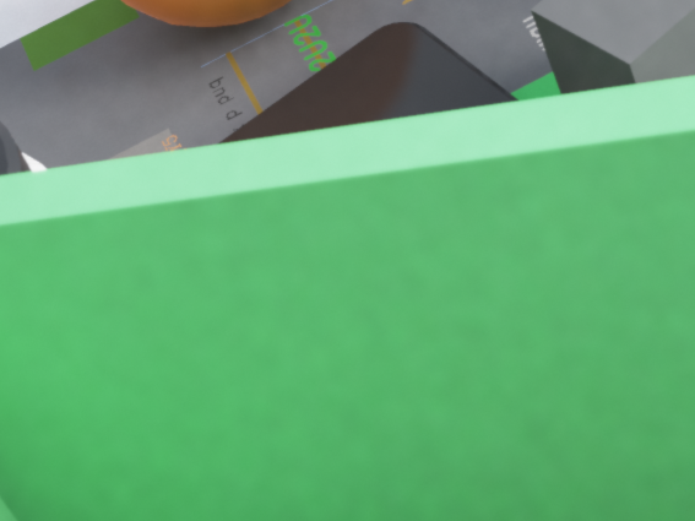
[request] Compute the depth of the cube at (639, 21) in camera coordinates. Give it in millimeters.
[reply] 559
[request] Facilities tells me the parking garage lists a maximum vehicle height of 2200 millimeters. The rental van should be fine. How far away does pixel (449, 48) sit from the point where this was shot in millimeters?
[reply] 616
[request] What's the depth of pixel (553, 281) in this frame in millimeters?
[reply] 367
